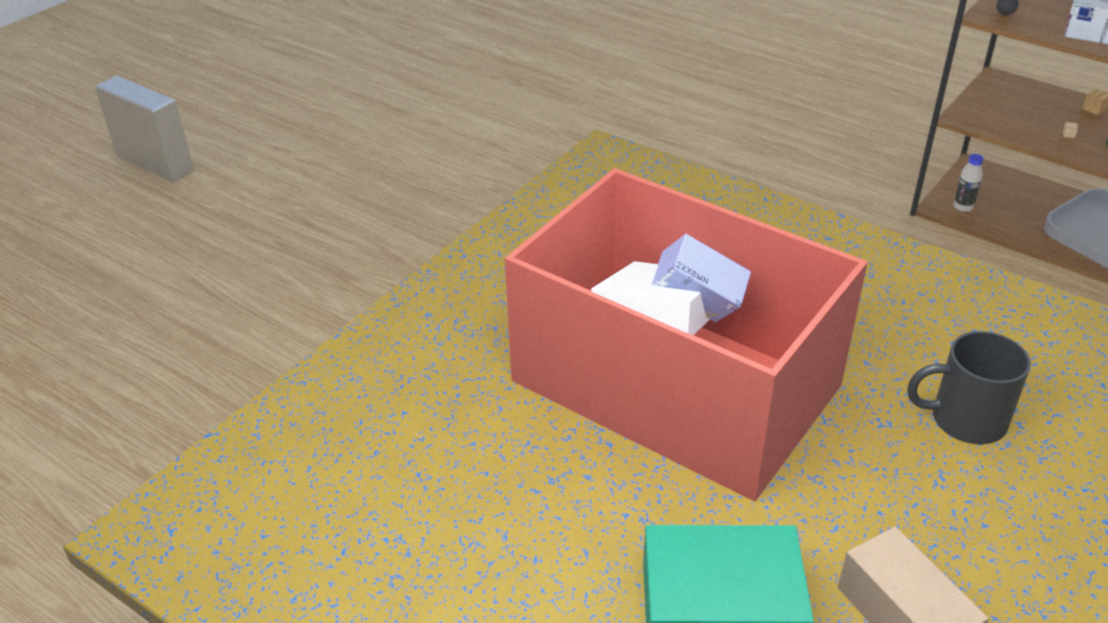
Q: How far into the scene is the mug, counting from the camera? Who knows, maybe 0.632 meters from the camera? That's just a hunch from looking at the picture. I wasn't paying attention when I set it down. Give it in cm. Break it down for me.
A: Physical span ≈ 9.6 cm
Opposite edges: (923, 367), (1018, 401)
Span in the image = √((1018 − 923)² + (401 − 367)²) = 101 px
Focal length ≈ 1110 px
Distance from the camera = focal length × physical span ÷ span in the image = 1110 × 9.6 ÷ 101 = 105.5 cm
